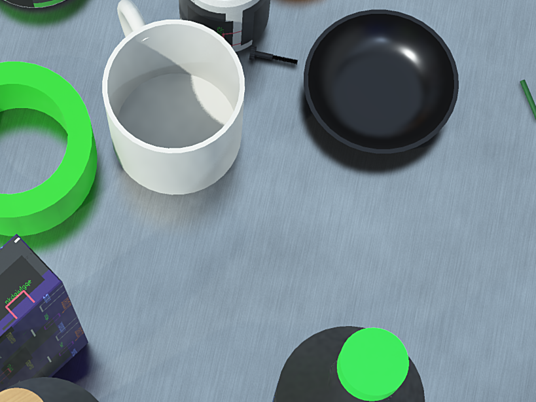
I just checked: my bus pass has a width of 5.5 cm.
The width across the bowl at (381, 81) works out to 10.2 cm.
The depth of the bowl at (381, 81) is 100.1 cm.
